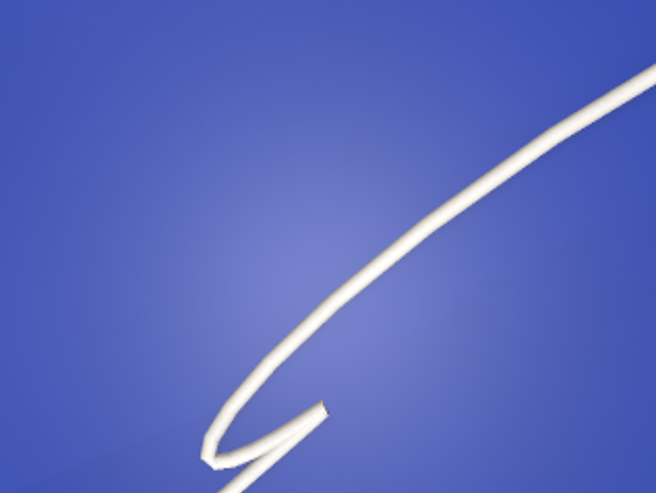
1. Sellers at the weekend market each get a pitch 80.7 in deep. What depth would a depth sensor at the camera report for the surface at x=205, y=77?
6.1 in.
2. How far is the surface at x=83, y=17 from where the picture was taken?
5.9 in.
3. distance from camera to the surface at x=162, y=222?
6.3 in.
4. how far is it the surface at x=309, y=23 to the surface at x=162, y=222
2.2 in.
